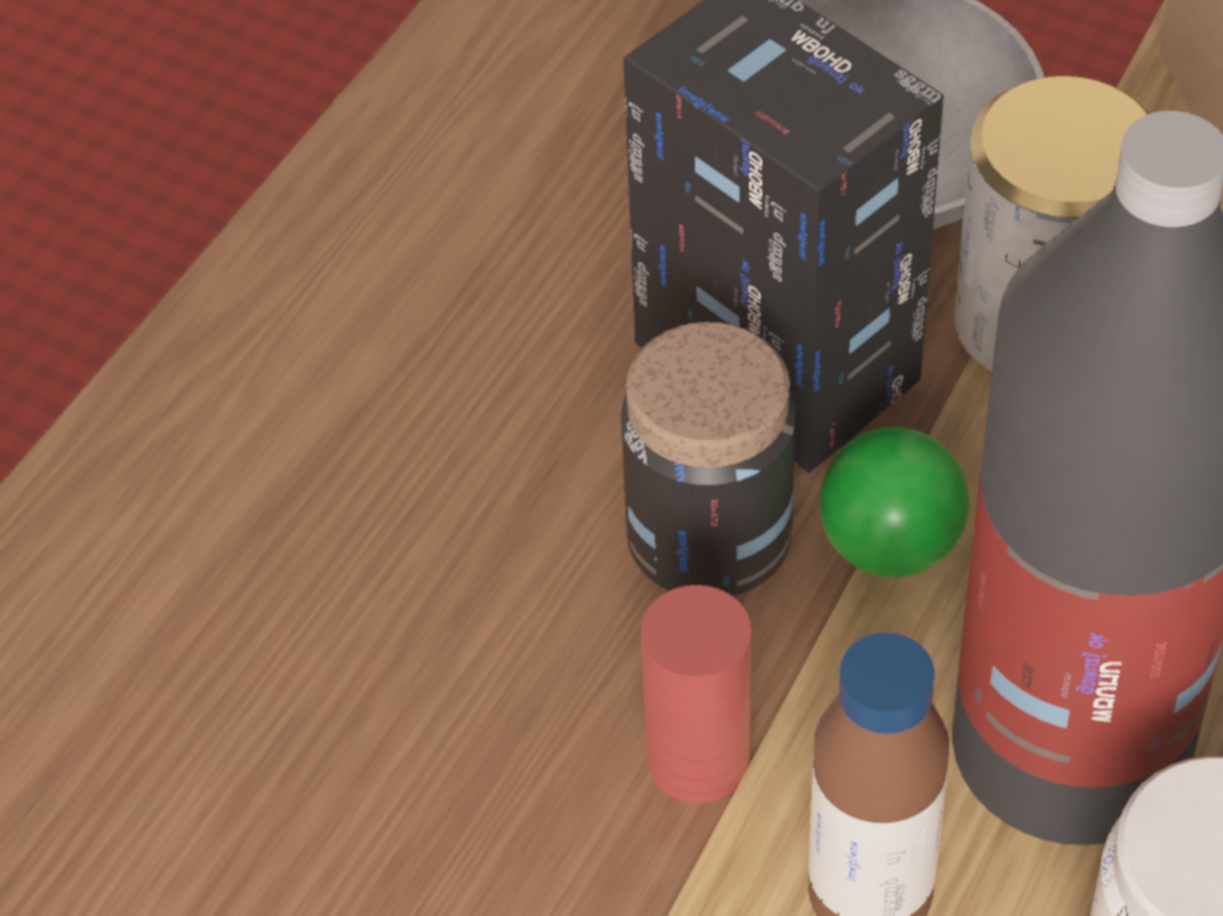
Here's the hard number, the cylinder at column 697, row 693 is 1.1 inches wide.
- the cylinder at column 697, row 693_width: 1.1 inches
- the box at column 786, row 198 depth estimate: 30.4 inches
